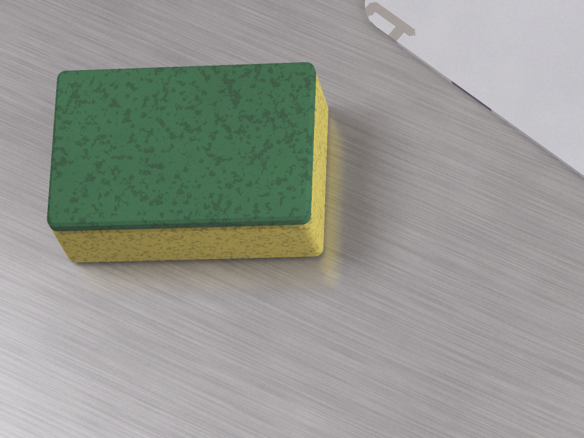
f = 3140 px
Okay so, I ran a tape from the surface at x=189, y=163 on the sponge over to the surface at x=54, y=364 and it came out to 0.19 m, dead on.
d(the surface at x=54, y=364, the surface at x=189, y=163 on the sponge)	0.19 m
